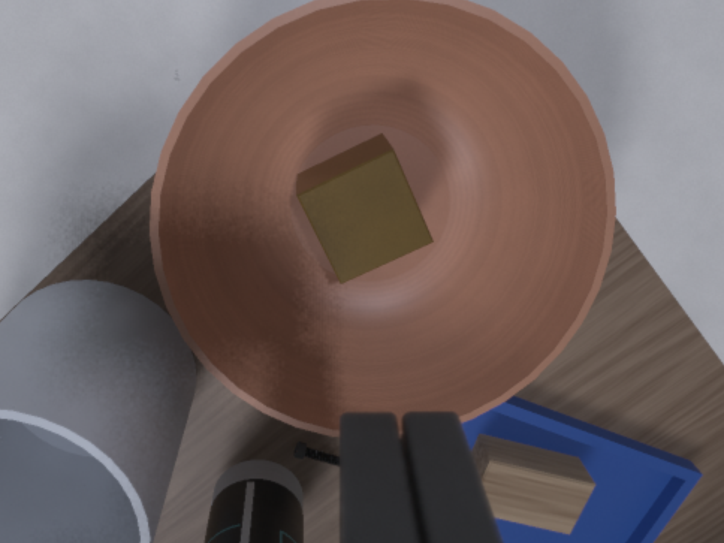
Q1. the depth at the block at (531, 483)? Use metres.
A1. The block at (531, 483) sits about 0.315m away.

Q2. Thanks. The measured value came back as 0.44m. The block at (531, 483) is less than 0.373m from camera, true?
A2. No

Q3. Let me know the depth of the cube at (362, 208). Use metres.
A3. 0.35m.

